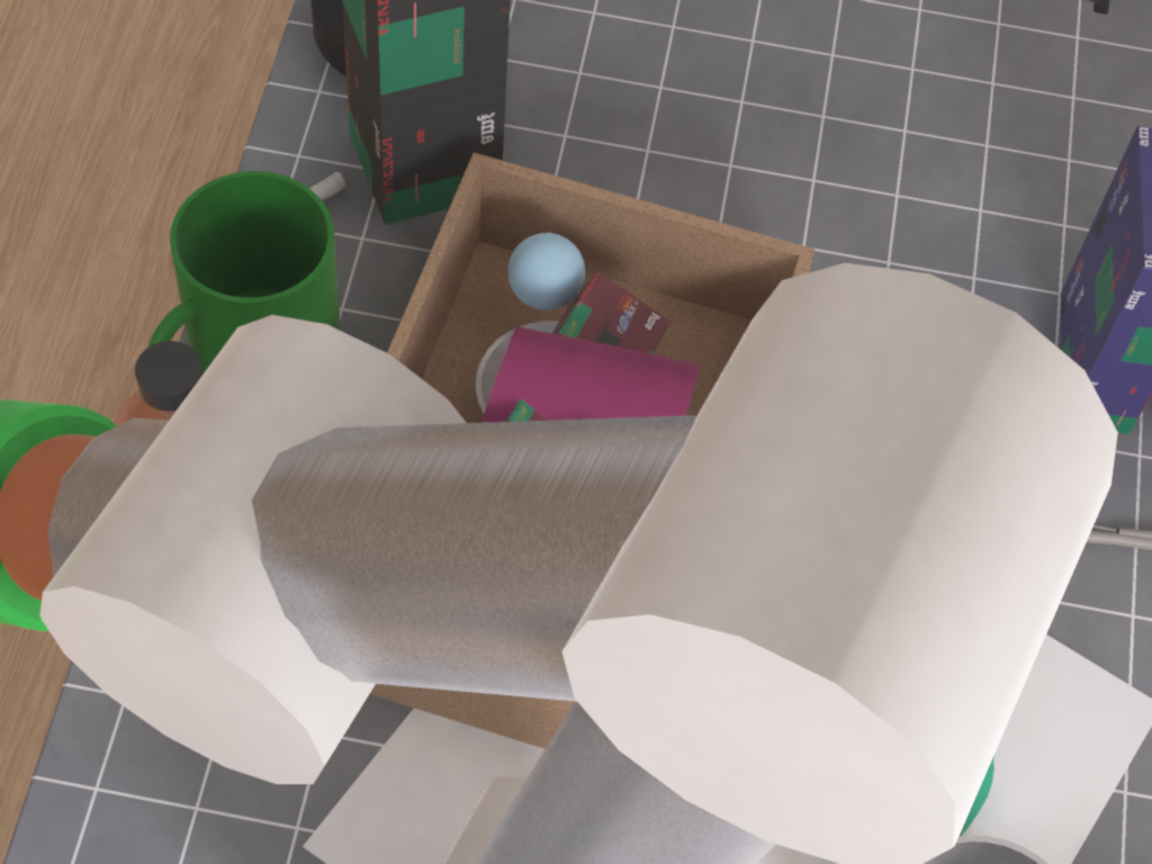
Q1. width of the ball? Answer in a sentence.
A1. I'd put it at 41 millimeters.

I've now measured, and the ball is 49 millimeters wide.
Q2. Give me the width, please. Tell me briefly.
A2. 49 millimeters, going by the figure you gave.

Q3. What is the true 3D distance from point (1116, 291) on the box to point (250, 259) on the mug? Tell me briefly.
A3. 565 millimeters

